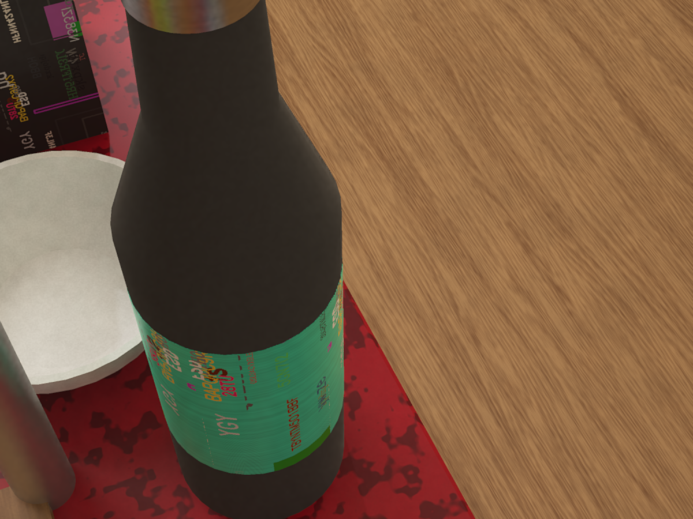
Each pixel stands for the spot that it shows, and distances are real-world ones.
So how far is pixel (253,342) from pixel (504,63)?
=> roughly 1595 mm
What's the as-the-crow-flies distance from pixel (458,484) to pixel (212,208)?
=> roughly 1188 mm
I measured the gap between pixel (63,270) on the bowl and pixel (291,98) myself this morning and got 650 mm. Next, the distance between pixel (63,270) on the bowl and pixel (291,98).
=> 650 mm
